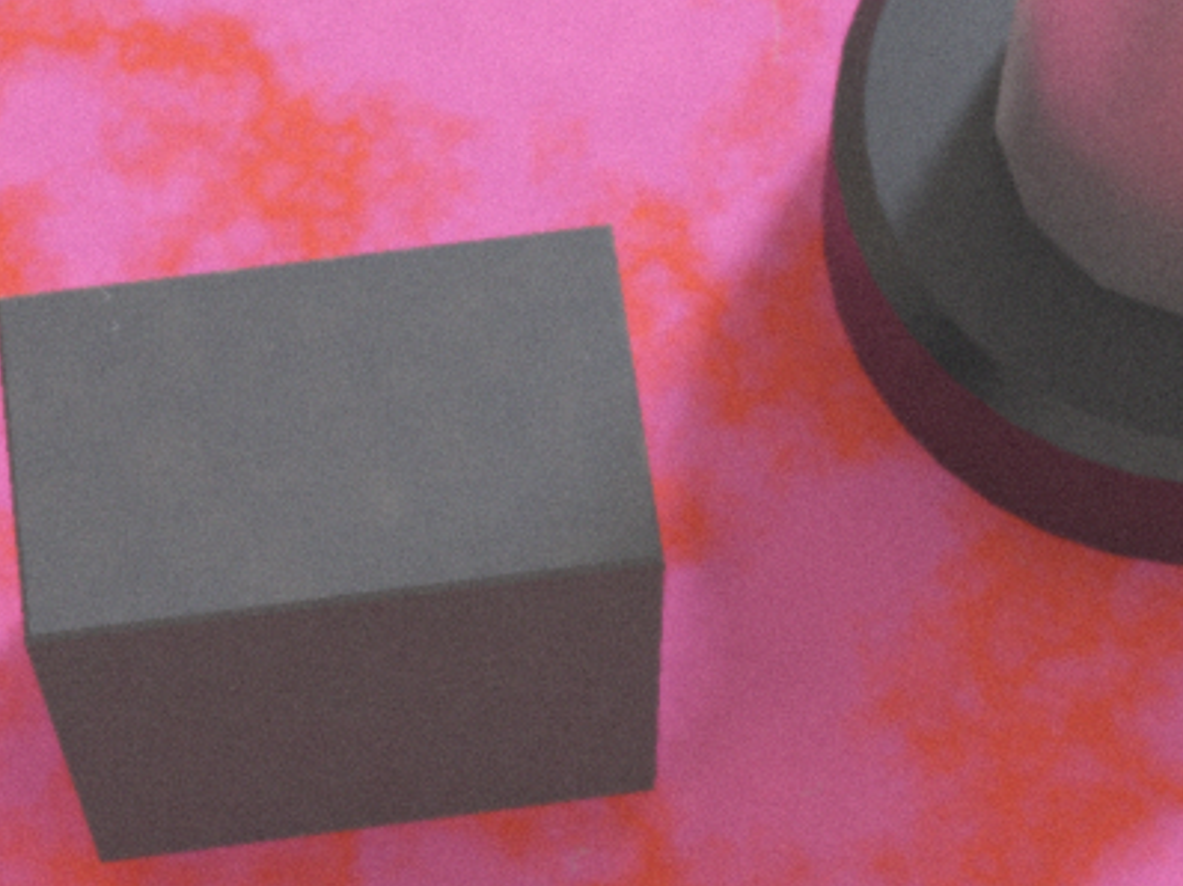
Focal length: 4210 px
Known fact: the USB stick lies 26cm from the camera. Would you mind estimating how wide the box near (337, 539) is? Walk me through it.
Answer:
Distance from the camera ≈ 47.2 cm
Opposite edges: (20, 583), (655, 507)
Span in pixels = √((655 − 20)² + (583 − 507)²) = 640 px
Actual span = distance from the camera × span in pixels ÷ focal length = 47.2 × 640 ÷ 4210 = 7.2 cm
